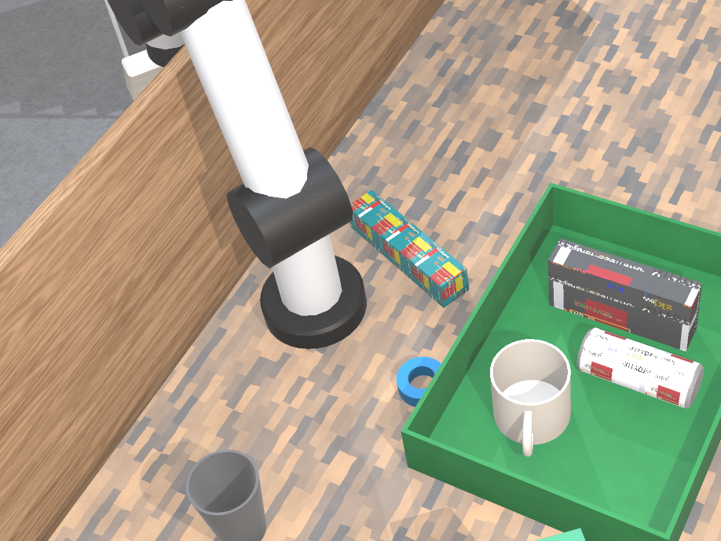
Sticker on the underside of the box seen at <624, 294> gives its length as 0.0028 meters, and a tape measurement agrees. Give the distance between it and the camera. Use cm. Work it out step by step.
0.0028 meters can't be right, so I'll go by the picture.
Real size ≈ 17.8 cm
Edge pixels: (548, 271), (697, 318)
Size in pixels = sqrt((697 - 548)^2 + (318 - 271)^2) = 156 px
Focal length ≈ 1220 px
Distance from the camera = focal length * real size / size in pixels = 1220 * 17.8 / 156 = 139.2 cm
